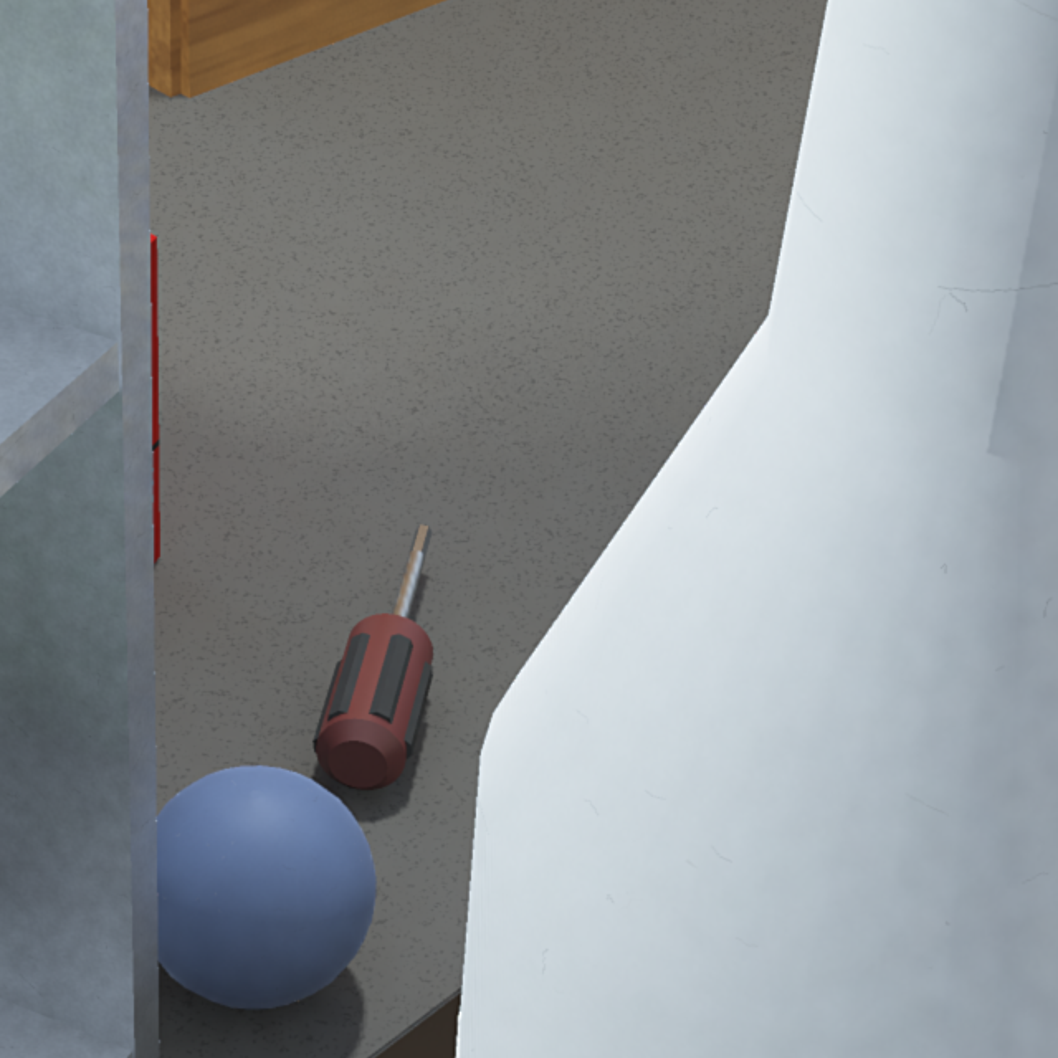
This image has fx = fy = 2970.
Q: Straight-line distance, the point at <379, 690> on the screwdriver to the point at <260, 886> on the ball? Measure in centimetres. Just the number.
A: 8.2
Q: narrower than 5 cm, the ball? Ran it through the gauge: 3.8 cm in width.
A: Yes.
